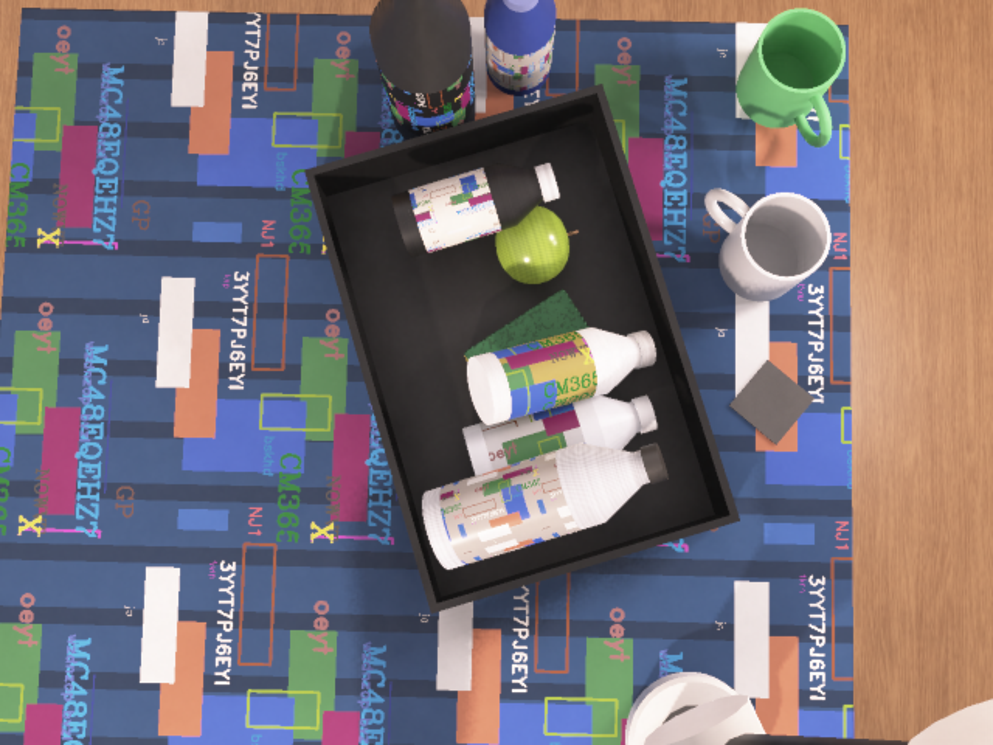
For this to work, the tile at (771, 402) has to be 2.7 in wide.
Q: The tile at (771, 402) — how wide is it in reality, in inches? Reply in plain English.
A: My estimate is 2.1 in.
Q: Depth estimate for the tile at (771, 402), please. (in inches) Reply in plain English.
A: Around 42.2 in.
